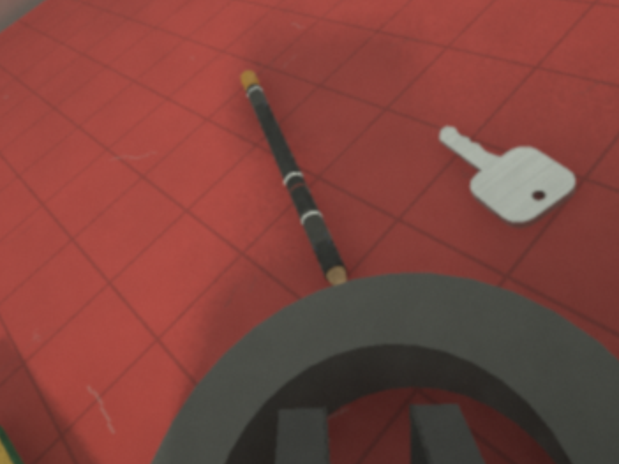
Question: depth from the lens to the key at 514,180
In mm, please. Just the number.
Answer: 180

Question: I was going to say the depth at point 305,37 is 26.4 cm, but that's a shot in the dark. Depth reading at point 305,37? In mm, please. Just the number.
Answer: 282

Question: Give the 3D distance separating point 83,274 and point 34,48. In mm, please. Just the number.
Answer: 262

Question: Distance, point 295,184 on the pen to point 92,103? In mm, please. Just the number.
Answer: 175

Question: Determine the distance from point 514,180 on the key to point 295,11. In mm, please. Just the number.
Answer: 175

